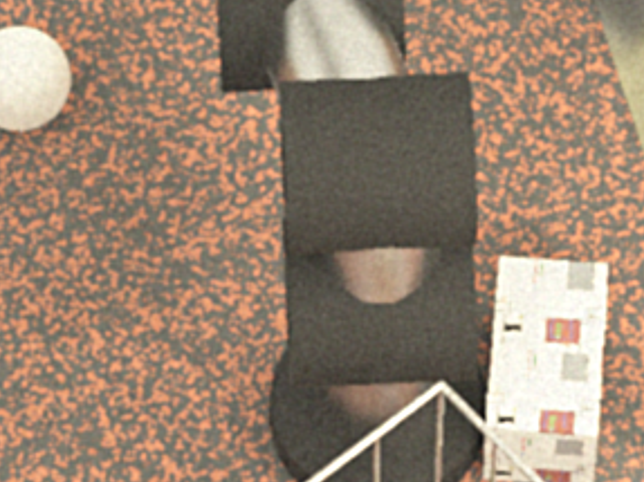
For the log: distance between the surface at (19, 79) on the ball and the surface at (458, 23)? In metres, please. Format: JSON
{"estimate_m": 0.31}

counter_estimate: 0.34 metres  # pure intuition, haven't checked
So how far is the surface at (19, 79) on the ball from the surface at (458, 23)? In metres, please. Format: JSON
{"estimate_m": 0.31}

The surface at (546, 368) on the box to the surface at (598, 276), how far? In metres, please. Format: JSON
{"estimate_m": 0.08}

